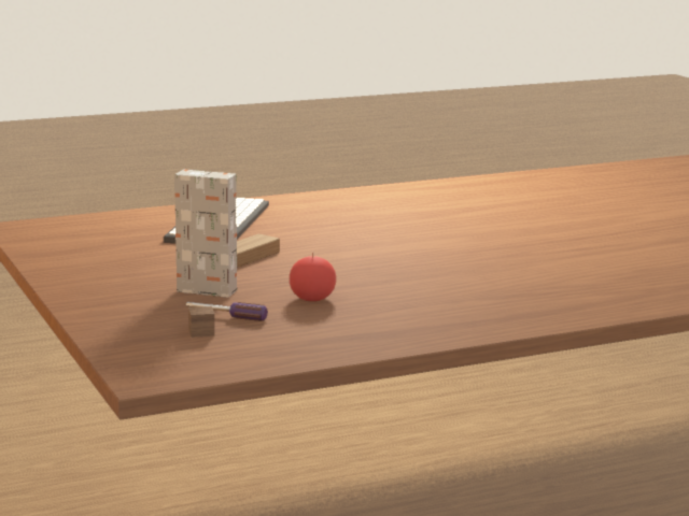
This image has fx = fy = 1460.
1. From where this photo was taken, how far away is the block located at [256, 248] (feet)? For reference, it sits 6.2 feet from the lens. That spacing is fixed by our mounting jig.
6.2 feet
